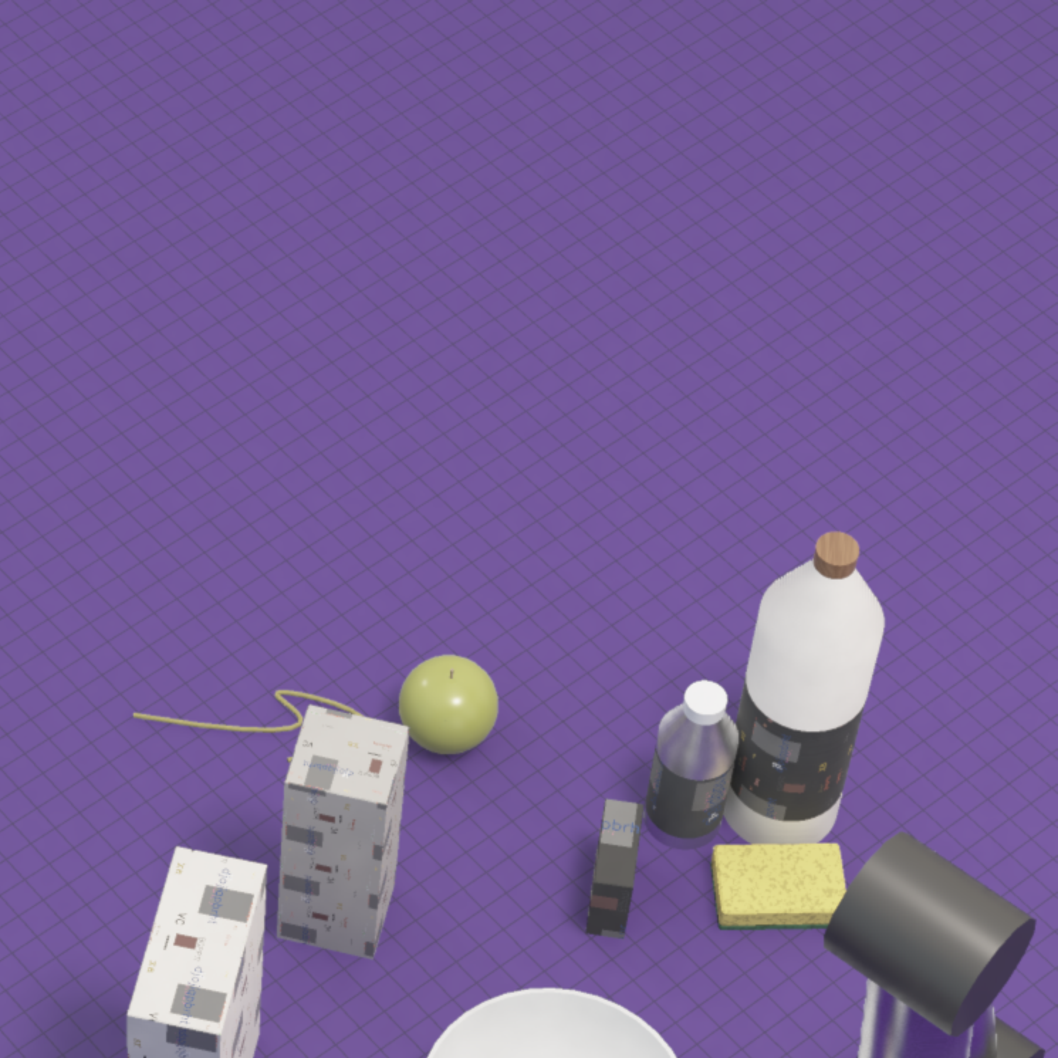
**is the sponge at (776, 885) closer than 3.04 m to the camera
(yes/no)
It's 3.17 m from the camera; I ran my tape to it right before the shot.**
No

